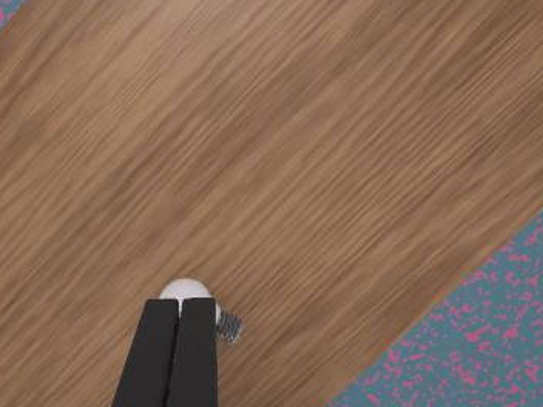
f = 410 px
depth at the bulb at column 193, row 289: 201 millimetres
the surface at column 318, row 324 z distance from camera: 236 millimetres
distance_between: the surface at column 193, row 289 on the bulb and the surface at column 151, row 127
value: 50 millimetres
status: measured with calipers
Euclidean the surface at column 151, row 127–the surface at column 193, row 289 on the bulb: 50 millimetres
